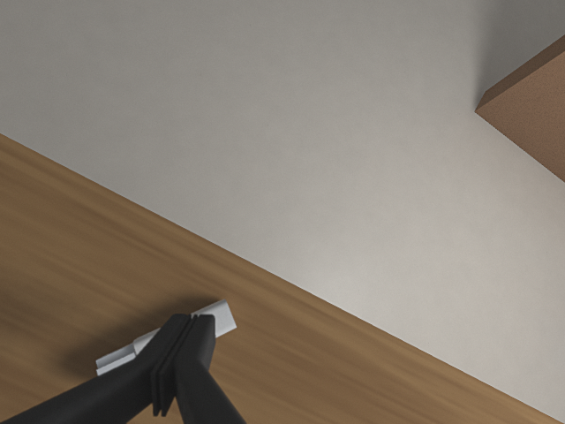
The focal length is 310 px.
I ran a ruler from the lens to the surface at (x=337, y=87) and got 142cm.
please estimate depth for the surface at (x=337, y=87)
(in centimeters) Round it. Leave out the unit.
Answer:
142
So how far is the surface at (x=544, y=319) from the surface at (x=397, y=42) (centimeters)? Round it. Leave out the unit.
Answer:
148
